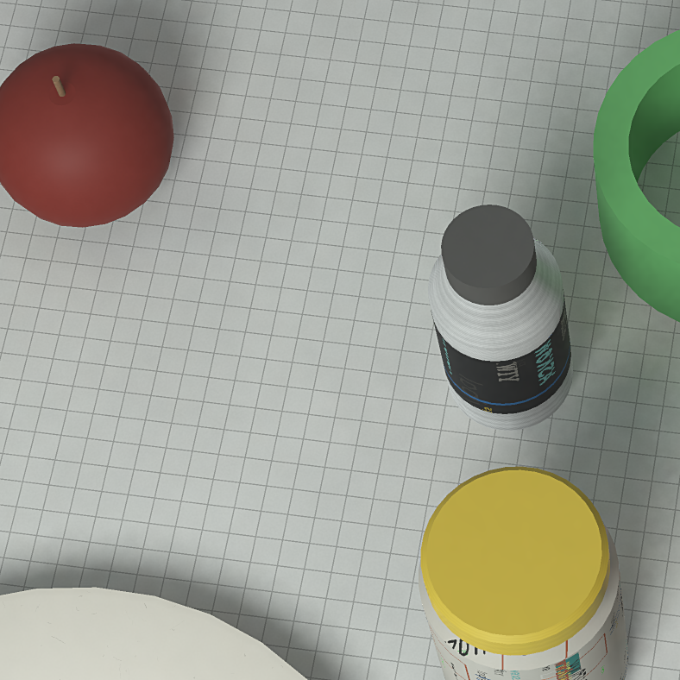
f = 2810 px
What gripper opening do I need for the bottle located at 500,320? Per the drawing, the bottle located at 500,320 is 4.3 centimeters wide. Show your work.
True size = 4.3 cm (your figure)
No estimate is needed, so the answer is 4.3 cm.
